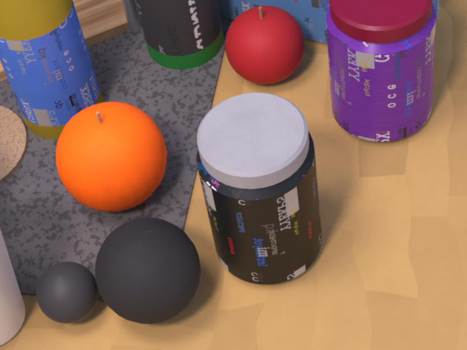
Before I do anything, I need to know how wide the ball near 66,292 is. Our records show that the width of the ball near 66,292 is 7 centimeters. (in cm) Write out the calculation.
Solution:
Physical size: about 7.0 cm, as given
Answer: 7.0 cm
